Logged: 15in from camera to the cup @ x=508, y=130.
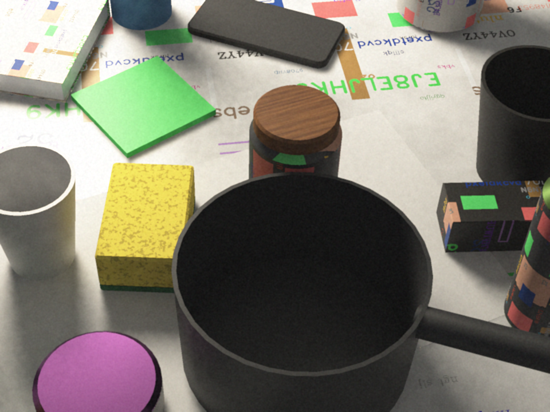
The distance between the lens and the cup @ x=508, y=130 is 15in.
